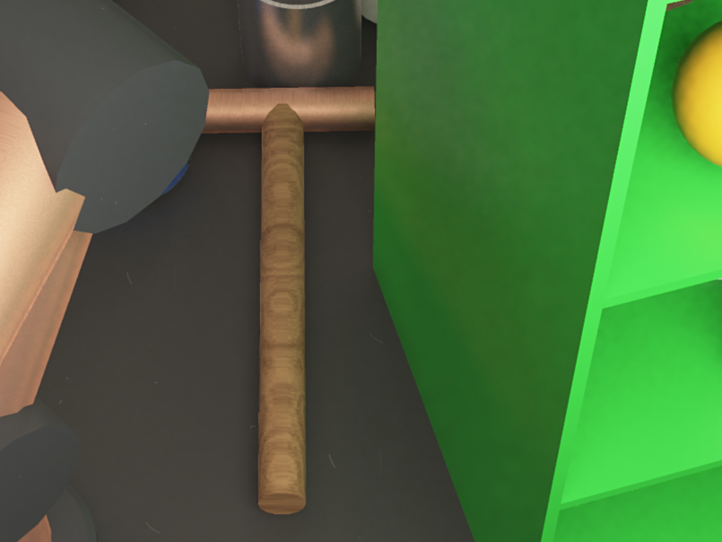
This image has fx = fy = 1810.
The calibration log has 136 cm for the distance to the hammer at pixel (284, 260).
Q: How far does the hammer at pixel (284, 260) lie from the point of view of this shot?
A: 136 cm
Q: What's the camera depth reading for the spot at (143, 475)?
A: 129.6 cm
